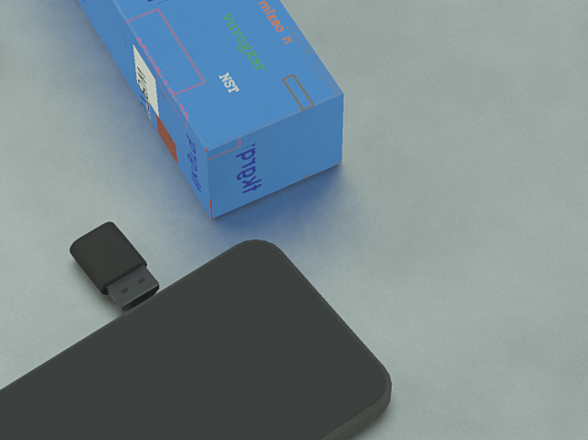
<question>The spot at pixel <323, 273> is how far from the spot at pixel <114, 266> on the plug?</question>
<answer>65 millimetres</answer>
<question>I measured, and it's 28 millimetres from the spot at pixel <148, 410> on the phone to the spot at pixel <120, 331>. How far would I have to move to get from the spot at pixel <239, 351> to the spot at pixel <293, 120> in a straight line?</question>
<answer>72 millimetres</answer>
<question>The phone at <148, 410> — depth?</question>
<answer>579 millimetres</answer>
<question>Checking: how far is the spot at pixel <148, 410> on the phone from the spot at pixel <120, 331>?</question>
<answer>28 millimetres</answer>
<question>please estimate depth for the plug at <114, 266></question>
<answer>607 millimetres</answer>
